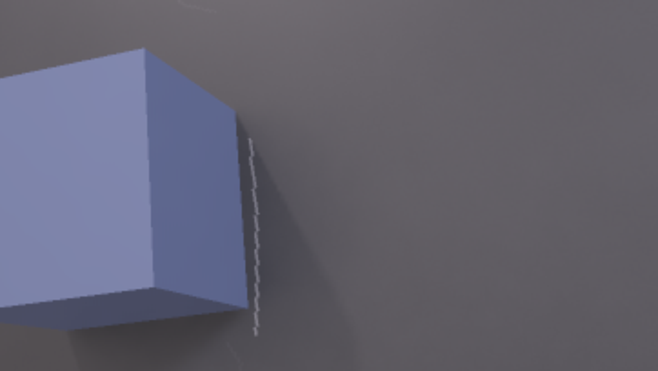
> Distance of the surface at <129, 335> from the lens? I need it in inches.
About 9.1 in from the camera.
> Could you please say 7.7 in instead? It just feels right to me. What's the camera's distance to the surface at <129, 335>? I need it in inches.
Around 9.1 in.
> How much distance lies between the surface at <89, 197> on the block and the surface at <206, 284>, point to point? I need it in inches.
1.2 in or so.
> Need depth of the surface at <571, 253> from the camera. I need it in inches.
Somewhere near 8.1 in.
